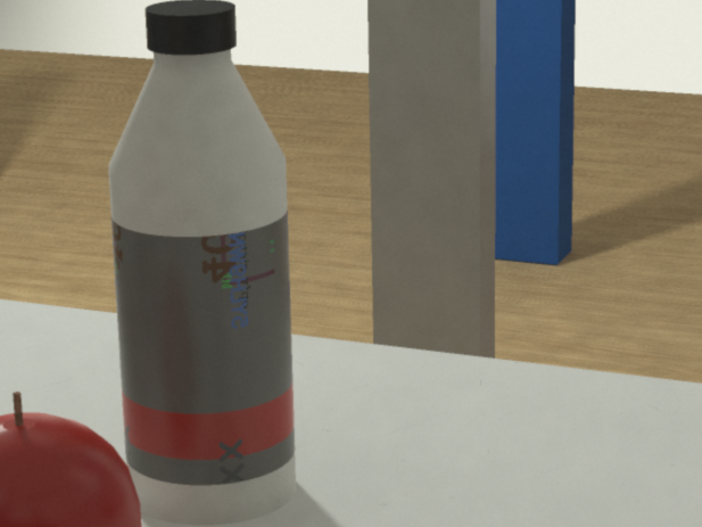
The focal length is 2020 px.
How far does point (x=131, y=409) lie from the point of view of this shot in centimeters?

Estimated at 69.4 cm.

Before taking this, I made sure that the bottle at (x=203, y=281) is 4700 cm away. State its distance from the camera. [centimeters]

That 4700 cm doesn't fit this picture. I'd estimate 66.5 cm.

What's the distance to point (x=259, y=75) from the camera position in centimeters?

Estimated at 558.6 cm.

